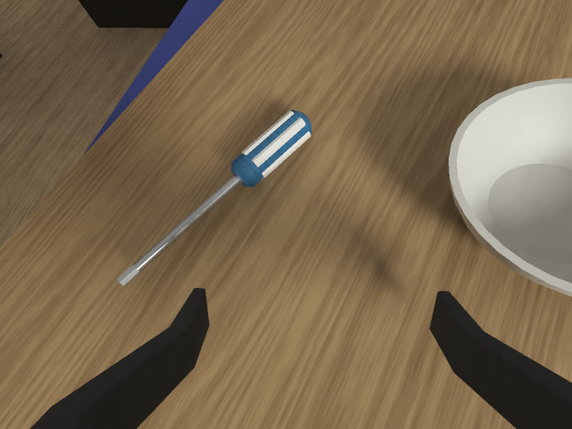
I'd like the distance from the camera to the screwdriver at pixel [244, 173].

Approximately 0.165 m.

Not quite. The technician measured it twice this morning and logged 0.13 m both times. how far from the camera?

0.13 m.

